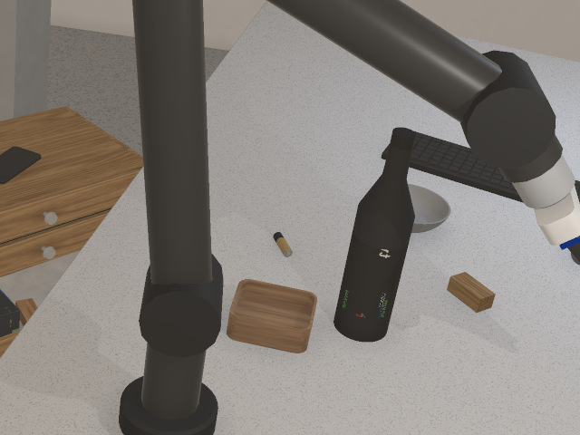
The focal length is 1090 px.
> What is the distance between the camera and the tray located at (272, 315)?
1502 mm
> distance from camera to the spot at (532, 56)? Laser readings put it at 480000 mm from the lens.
I think there's been a mix-up: it looks like 2582 mm, not 480000 mm.
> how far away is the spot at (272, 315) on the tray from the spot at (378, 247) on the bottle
191 mm
